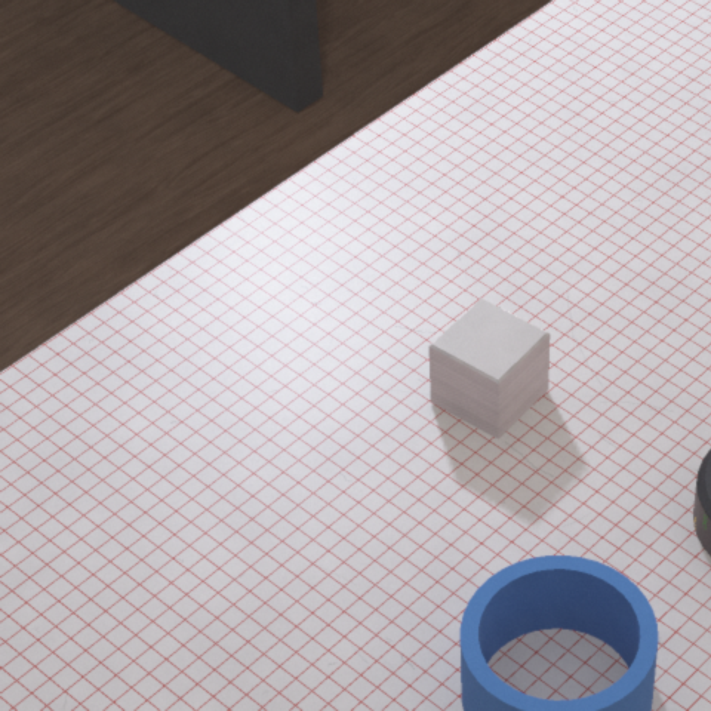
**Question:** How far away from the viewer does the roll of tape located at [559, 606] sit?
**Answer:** 1.02 meters

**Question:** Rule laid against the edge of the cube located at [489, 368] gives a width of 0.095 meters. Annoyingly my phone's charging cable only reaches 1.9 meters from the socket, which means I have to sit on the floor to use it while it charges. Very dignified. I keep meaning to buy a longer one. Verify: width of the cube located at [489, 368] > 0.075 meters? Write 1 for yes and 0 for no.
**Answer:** 1

